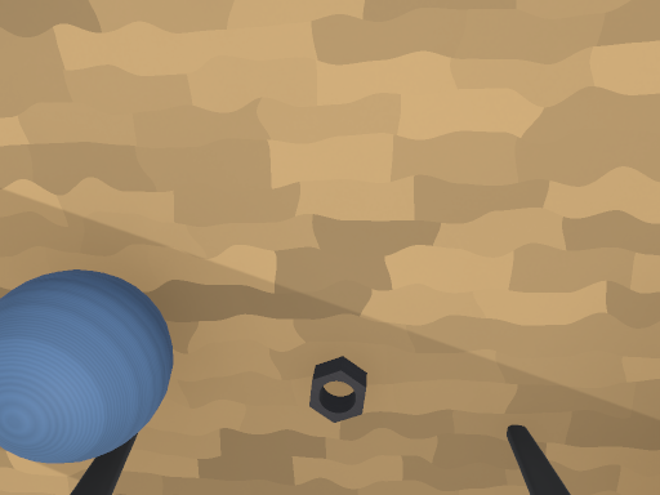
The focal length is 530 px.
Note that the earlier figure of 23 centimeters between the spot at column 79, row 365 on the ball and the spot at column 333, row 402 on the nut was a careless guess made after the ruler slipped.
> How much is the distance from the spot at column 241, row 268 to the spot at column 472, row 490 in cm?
I'd say 8 centimeters.
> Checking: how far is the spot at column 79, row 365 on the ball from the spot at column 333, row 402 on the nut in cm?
About 6 centimeters, straight-line.
